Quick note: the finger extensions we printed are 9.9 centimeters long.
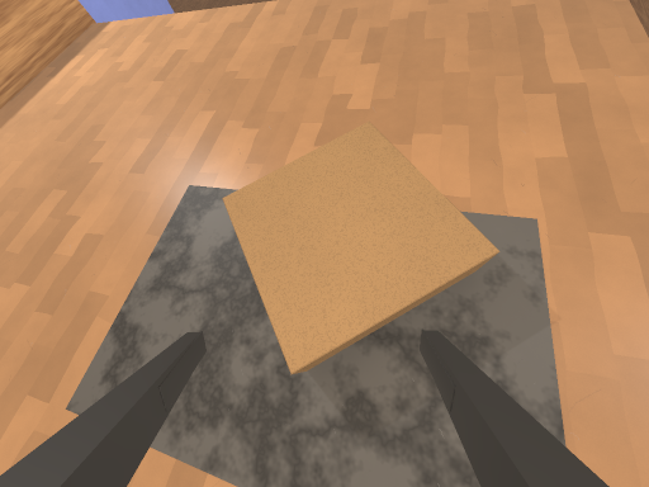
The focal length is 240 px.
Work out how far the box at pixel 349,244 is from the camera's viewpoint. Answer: About 18.8 centimeters
